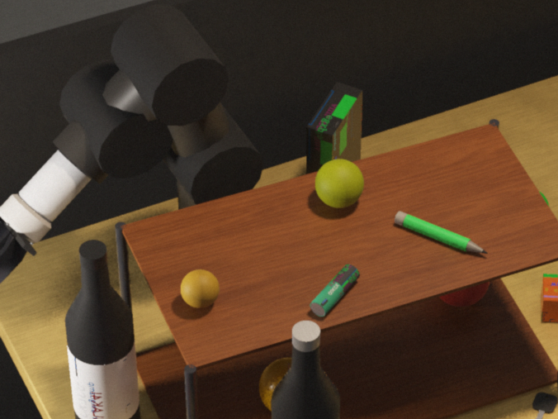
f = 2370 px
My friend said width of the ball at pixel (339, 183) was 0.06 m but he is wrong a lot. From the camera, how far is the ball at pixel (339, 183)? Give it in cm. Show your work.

Physical span: about 5.5 cm
Edge pixels: (315, 183), (363, 183)
Span in pixels = 363 - 315 = 48 px
Distance = focal length * physical span / span in pixels = 2370 * 5.5 / 48 = 271.6 cm
